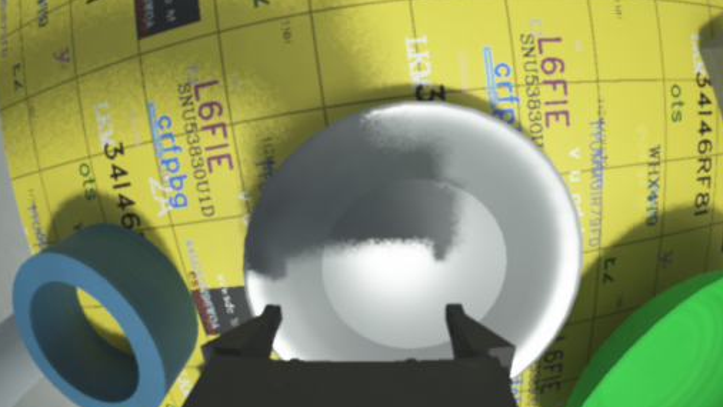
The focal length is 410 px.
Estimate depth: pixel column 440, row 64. about 17.7 centimeters
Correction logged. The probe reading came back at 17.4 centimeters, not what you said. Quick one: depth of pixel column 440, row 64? 17.4 centimeters
